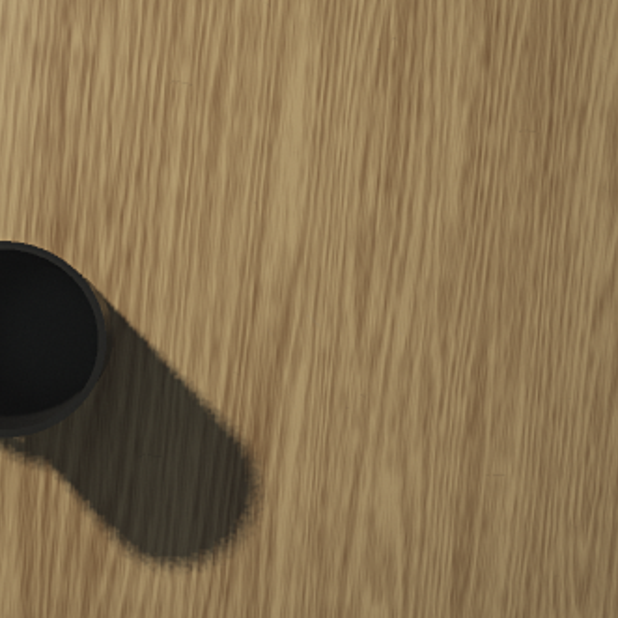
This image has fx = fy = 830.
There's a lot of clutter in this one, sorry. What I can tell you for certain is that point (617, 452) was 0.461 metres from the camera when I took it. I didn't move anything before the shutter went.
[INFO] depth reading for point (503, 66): 0.45 metres
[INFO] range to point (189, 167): 0.415 metres
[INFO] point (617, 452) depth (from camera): 0.461 metres
